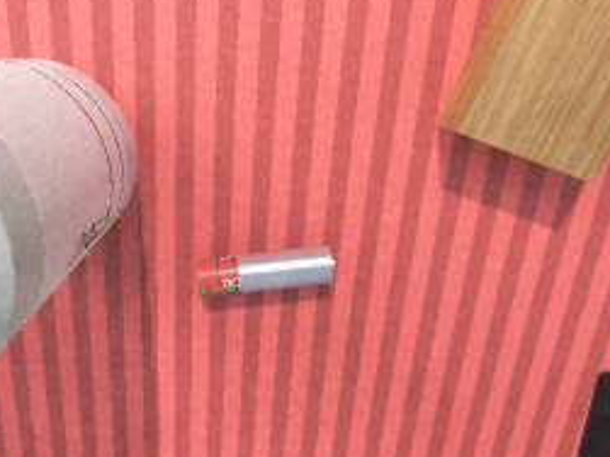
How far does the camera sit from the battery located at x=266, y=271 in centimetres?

20.4 centimeters

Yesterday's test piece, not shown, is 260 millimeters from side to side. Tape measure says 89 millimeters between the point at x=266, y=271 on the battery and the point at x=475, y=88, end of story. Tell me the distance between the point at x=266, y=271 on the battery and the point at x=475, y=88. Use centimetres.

8.9 centimeters

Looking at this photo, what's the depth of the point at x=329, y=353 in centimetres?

23 centimeters

